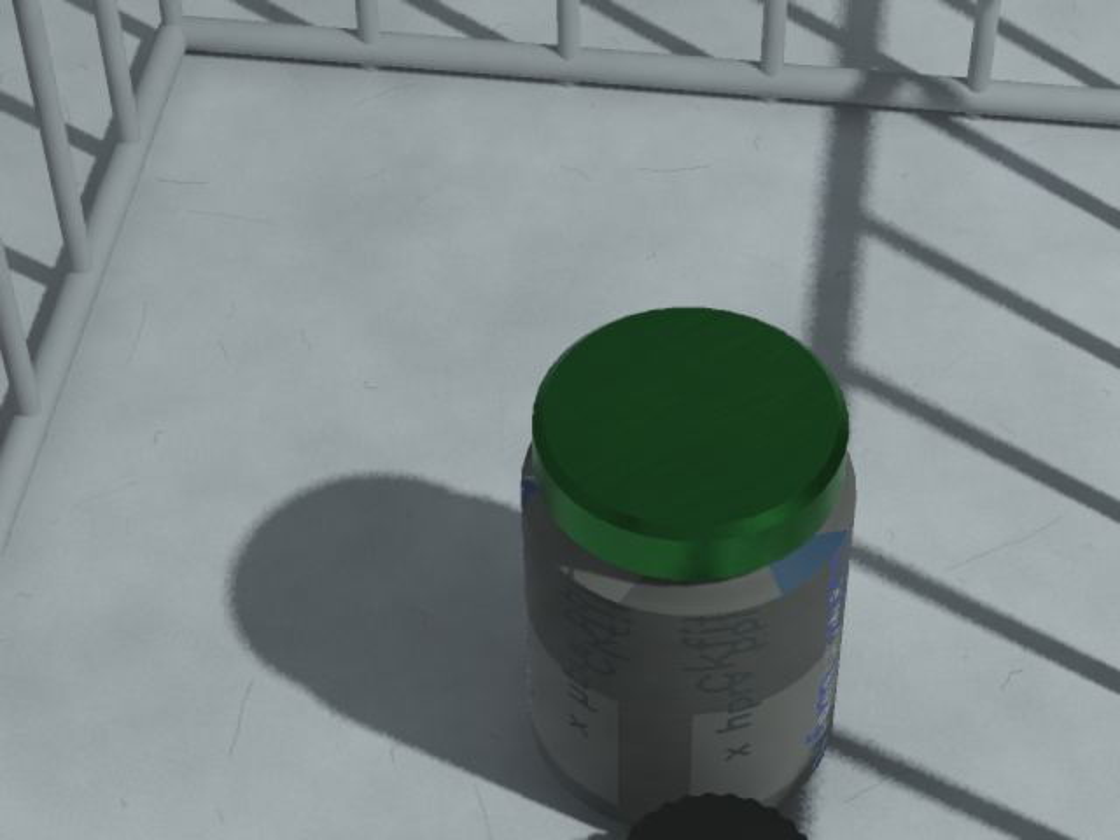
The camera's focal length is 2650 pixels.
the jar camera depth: 18.8 inches
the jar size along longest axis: 3.8 inches
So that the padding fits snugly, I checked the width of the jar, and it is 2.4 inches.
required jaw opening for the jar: 2.4 inches
